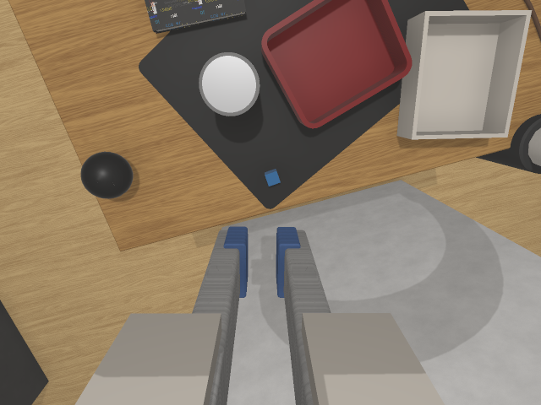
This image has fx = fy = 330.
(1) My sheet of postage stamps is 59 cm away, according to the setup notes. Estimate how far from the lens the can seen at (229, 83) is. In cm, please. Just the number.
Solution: 35.9
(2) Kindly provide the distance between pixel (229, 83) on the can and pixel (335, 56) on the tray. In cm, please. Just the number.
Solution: 18.8
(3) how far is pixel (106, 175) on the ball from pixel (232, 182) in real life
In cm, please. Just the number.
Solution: 17.5
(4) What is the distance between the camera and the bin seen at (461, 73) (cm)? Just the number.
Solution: 48
